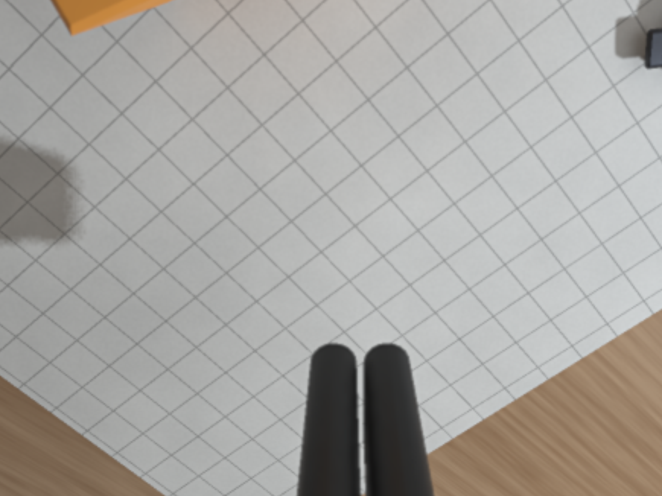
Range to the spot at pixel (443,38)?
~12.9 centimeters

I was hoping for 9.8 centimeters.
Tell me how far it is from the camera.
~12.9 centimeters

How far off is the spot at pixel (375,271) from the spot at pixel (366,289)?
~0.6 centimeters

